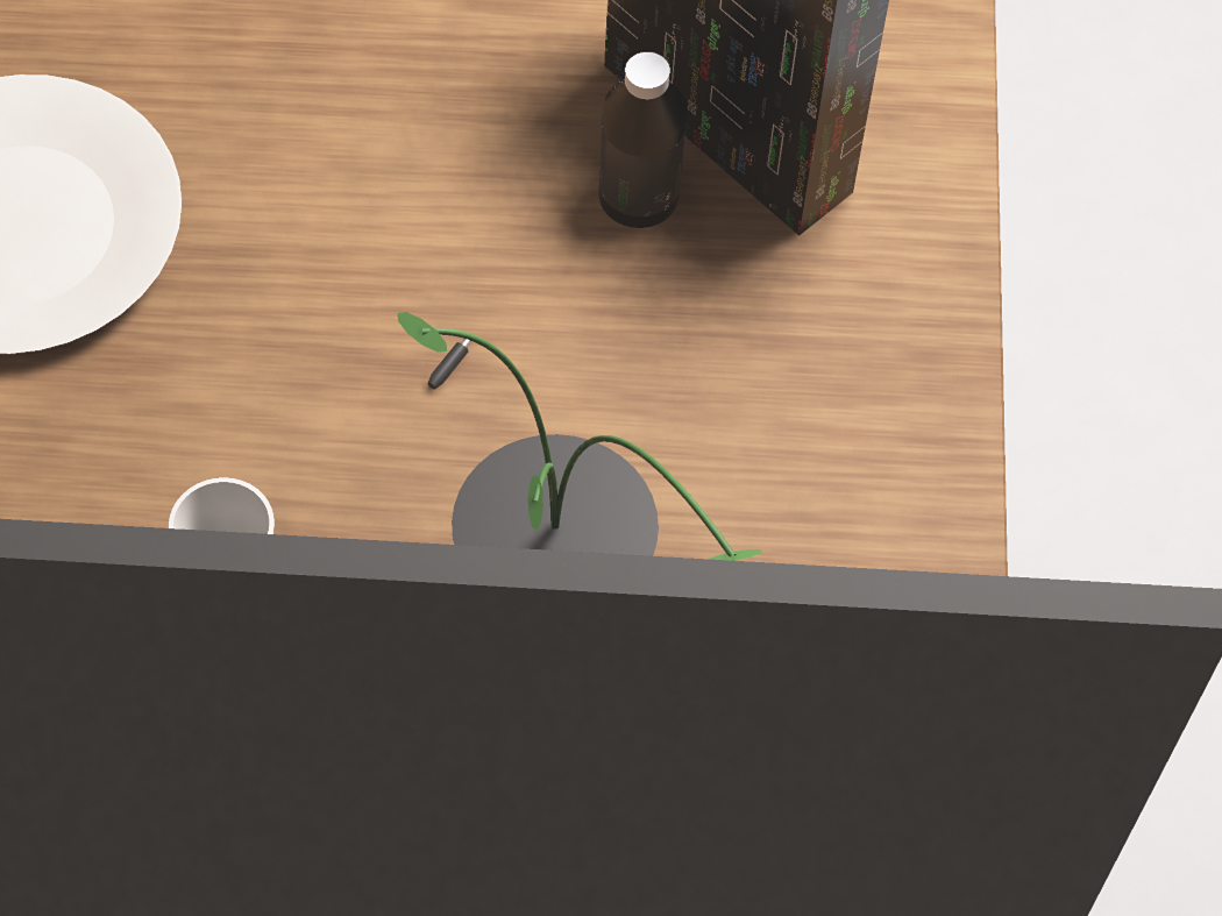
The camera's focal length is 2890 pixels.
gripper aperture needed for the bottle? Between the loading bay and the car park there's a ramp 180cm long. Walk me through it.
Distance ≈ 200.7 cm
Edges: (602, 137), (683, 143)
Span in the image = √((683 − 602)² + (143 − 137)²) = 81 px
Real span = distance × span in the image / focal length = 200.7 × 81 / 2890 = 5.6 cm
